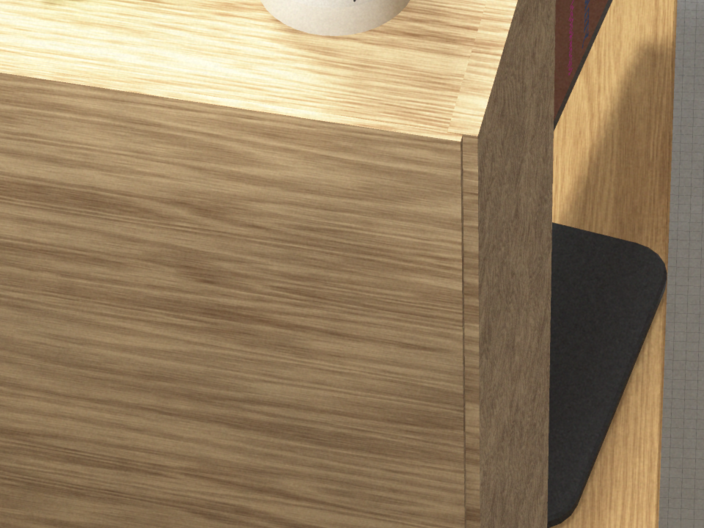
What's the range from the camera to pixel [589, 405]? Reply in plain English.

About 2.14m.

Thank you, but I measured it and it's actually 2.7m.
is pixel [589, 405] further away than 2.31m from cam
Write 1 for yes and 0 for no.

1

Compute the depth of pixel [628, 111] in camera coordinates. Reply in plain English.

The camera is 2.91m from pixel [628, 111].

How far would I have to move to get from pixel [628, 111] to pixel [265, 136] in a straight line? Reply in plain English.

1.15m

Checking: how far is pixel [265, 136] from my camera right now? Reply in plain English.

It's 1.79m away.

